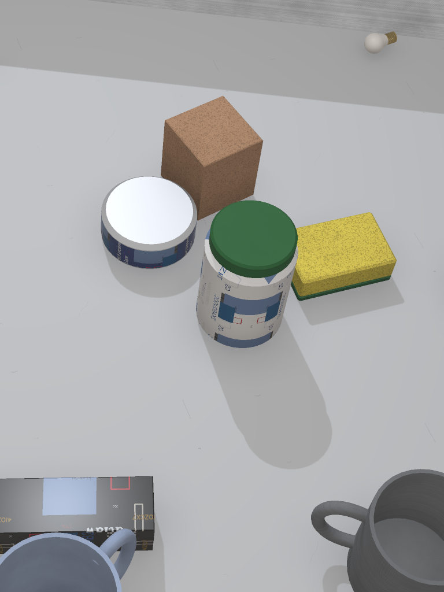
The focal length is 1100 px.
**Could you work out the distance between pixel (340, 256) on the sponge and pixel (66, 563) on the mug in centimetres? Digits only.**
37.4

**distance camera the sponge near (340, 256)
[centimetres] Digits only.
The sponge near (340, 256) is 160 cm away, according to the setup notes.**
160

